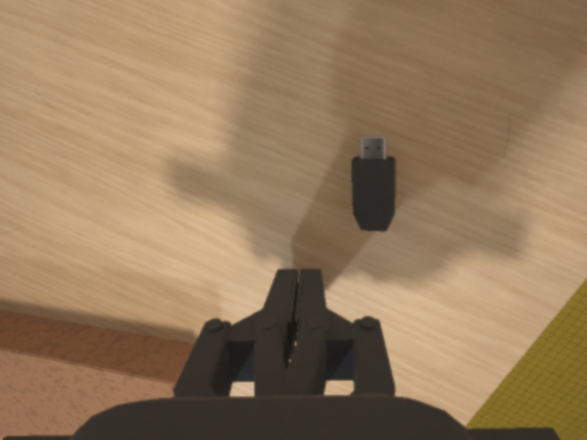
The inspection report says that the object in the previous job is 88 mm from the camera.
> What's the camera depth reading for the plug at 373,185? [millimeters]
110 mm
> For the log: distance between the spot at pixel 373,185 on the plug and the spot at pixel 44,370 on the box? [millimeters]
168 mm
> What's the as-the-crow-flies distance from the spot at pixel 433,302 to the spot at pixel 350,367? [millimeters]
44 mm
